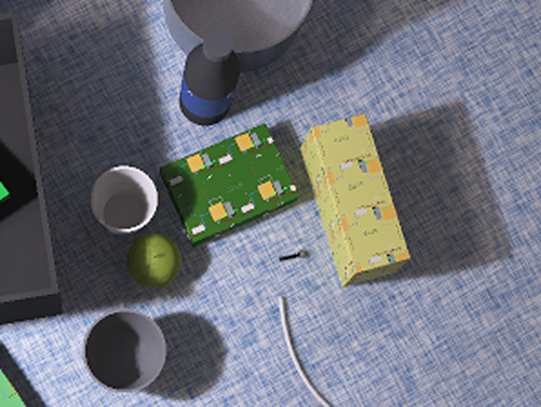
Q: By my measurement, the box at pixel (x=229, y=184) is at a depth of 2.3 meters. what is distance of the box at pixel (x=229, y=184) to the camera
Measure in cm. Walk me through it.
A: Distance ≈ 230.0 cm (from the question)
There's nothing to calculate: the depth is 230.0 cm.
